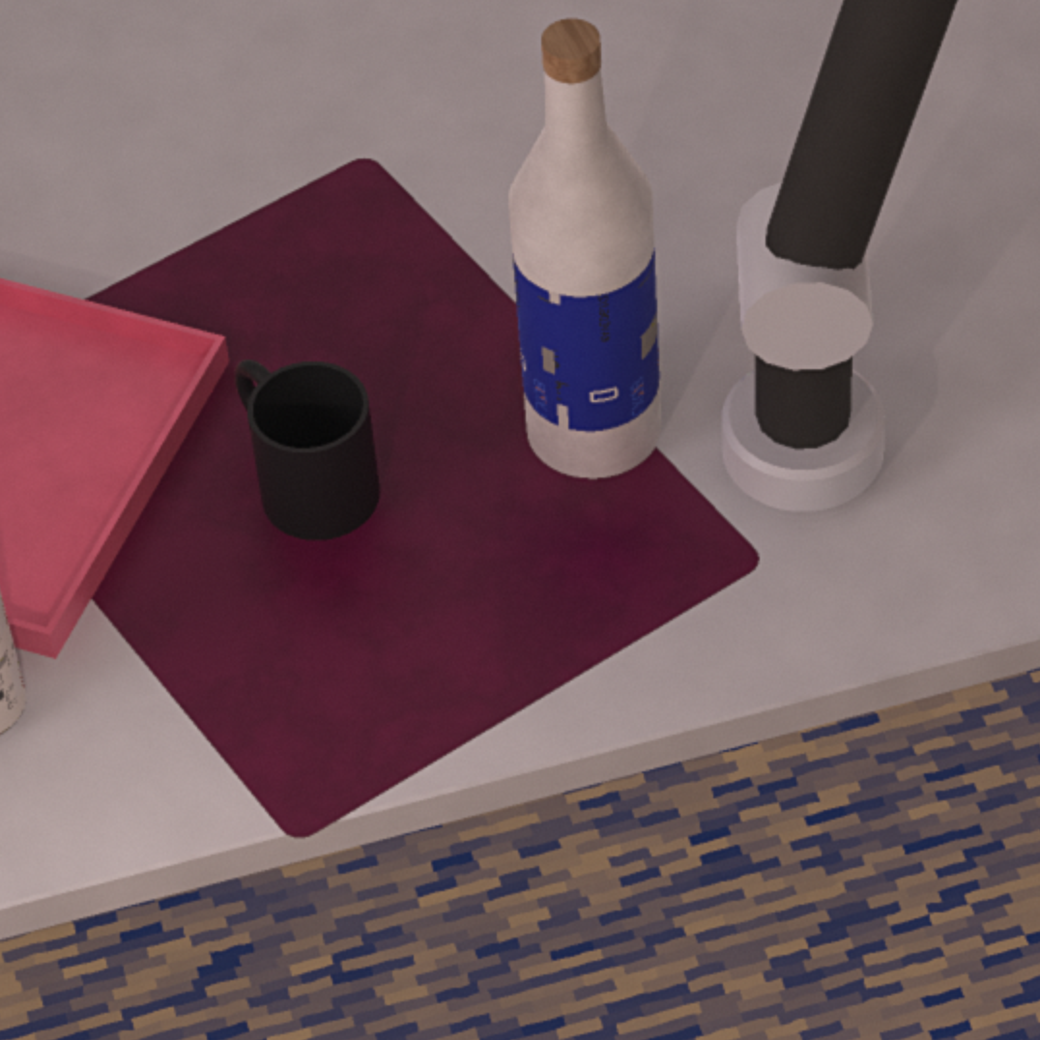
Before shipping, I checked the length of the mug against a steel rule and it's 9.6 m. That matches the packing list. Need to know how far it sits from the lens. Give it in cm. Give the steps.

9.6 m can't be right, so I'll go by the picture.
Actual span ~ 9.6 cm
Edge pixels: (296, 364), (334, 536)
Apparent span = sqrt((334 - 296)**2 + (536 - 364)**2) = 176 px
Focal length ~ 3820 px
Distance = focal length * actual span / apparent span = 3820 * 9.6 / 176 = 208.4 cm
